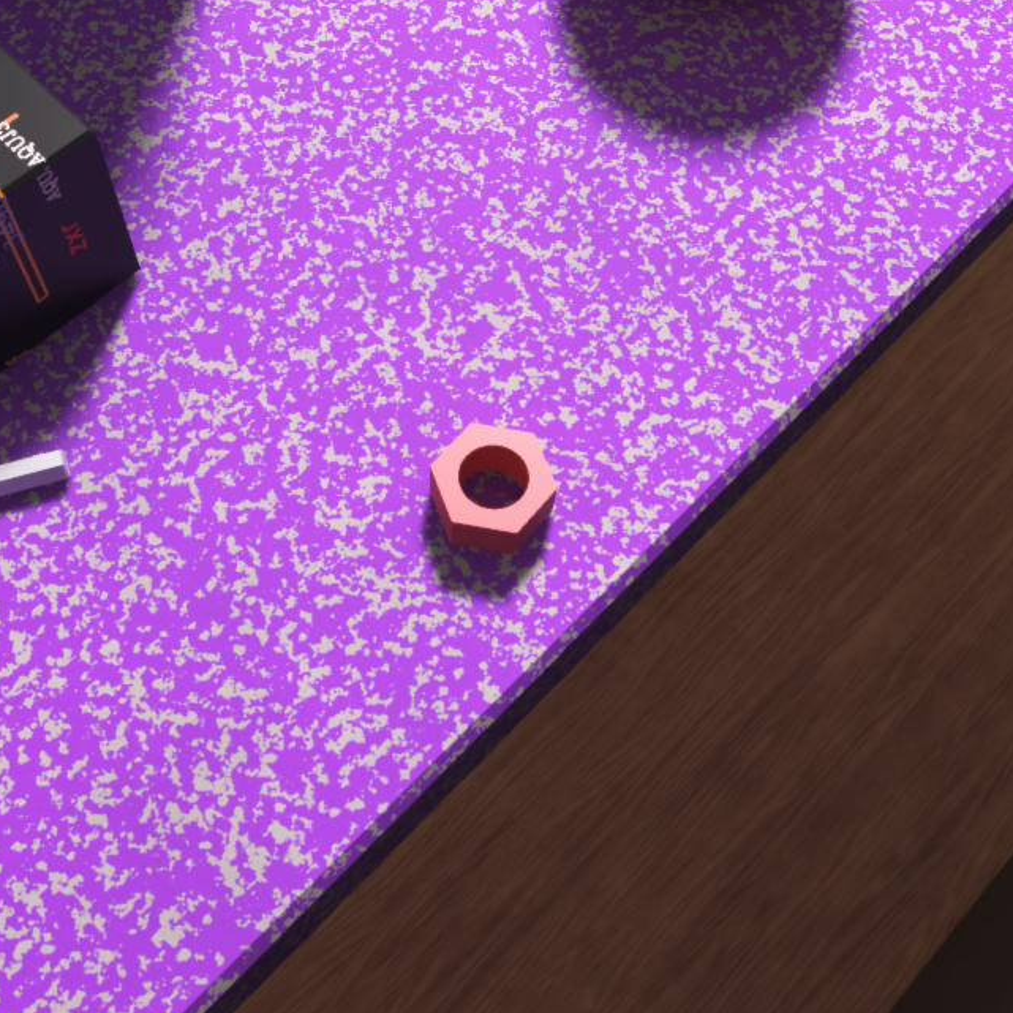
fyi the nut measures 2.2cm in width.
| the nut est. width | 2.2cm |
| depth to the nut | 23.9cm |
